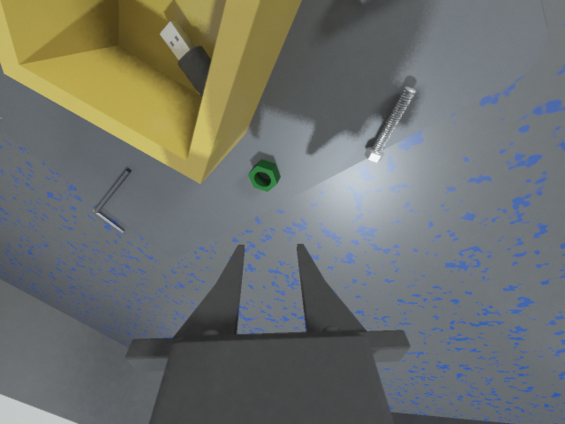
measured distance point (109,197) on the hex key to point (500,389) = 42.2 cm
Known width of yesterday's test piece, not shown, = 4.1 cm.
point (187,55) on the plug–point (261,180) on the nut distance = 7.3 cm
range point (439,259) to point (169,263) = 24.8 cm
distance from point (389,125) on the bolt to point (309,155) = 4.3 cm
